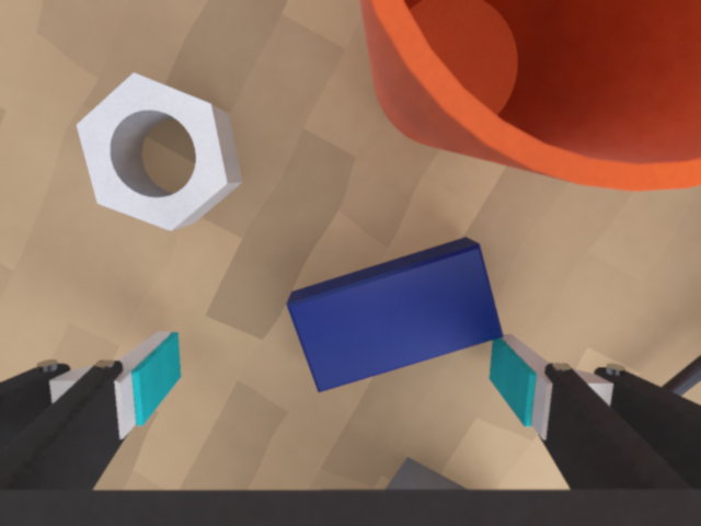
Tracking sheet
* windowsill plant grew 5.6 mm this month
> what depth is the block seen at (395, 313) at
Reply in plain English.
I'd estimate 138 mm.
